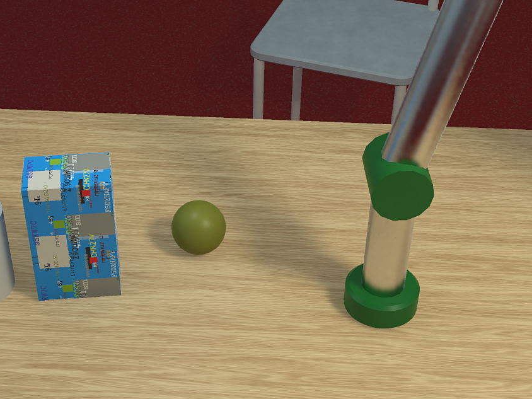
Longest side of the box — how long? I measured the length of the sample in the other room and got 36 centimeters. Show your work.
Depth ≈ 112.9 cm
Endpoints: (64, 155), (76, 298)
Apparent size = √((76 - 64)² + (298 - 155)²) = 144 px
Focal length ≈ 990 px
Actual size = depth × apparent size / focal length = 112.9 × 144 / 990 = 16.4 cm
